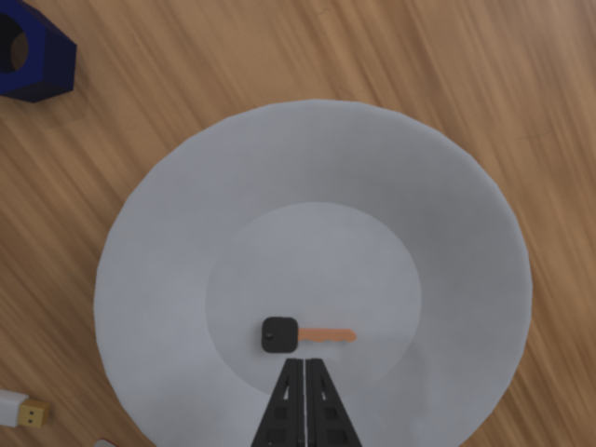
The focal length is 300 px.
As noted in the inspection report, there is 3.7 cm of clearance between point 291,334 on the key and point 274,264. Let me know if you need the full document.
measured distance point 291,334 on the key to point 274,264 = 3.7 cm
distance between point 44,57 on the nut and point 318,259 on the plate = 13.5 cm
